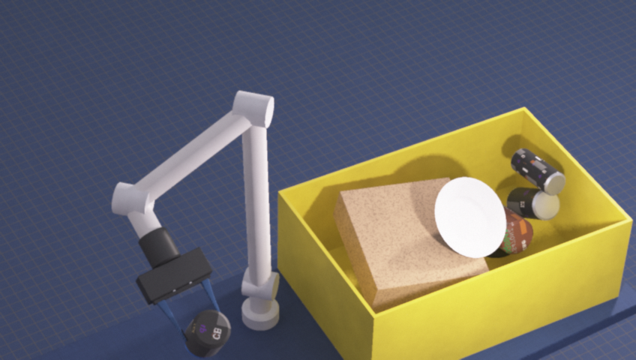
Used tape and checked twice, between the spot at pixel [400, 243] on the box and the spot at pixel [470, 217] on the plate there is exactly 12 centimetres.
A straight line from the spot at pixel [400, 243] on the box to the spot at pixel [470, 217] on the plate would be 12 centimetres long.
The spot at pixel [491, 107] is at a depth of 404 centimetres.
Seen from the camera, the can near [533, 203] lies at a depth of 283 centimetres.
